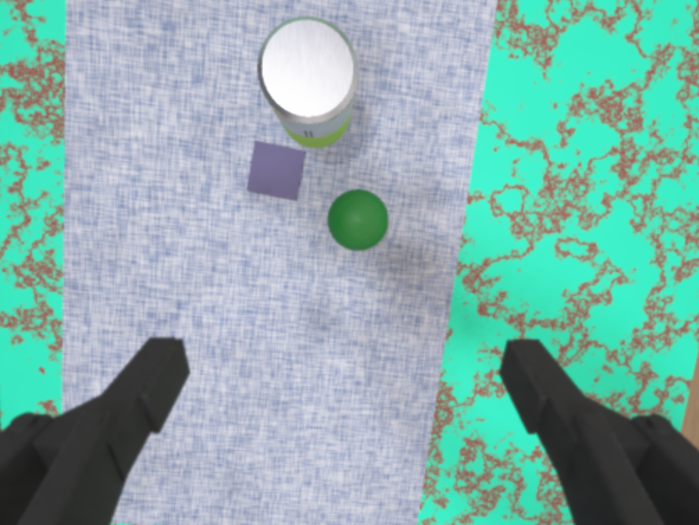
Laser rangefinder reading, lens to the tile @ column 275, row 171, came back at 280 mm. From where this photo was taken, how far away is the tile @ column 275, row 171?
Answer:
280 mm.
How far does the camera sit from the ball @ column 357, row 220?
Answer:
251 mm.
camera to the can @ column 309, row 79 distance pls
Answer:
190 mm.
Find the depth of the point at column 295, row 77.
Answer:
189 mm.
